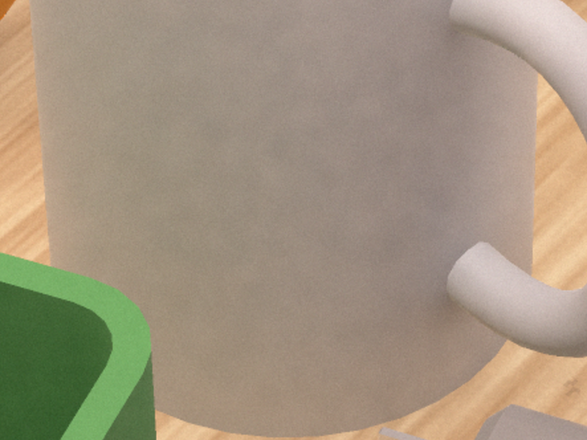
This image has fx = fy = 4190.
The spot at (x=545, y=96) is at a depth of 690 millimetres.
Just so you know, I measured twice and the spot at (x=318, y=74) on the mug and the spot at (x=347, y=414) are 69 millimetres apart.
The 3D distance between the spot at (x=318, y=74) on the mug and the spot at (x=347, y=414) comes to 69 millimetres.
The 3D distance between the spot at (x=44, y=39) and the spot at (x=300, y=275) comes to 50 millimetres.
